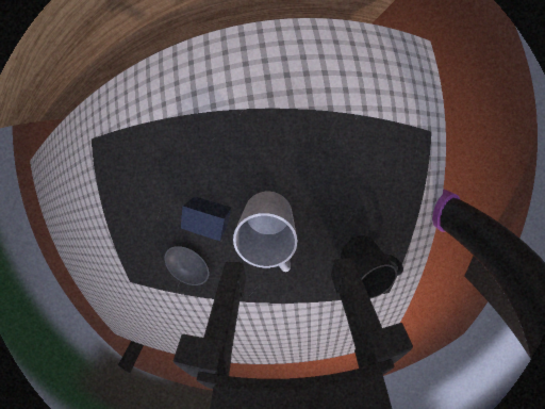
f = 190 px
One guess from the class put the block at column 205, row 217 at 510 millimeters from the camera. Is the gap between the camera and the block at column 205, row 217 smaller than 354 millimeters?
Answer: yes
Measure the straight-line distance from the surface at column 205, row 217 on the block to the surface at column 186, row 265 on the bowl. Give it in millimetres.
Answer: 159 millimeters
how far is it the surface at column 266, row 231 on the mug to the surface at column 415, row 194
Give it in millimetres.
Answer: 294 millimeters
